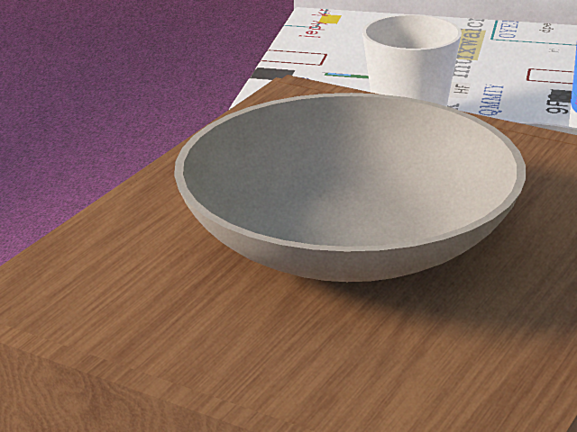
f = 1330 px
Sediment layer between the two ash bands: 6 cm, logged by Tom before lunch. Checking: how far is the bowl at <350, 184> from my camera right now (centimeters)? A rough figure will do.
50 cm.

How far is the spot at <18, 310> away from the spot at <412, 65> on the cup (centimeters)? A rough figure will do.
75 cm.

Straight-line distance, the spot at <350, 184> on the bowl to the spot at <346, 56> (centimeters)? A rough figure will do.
89 cm.

